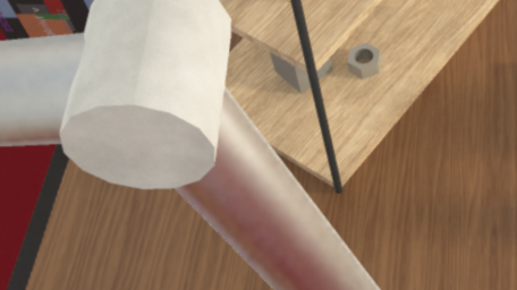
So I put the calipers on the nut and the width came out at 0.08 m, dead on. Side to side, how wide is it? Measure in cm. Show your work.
True size = 8.0 cm (from the question)
No estimate is needed, so the answer is 8.0 cm.
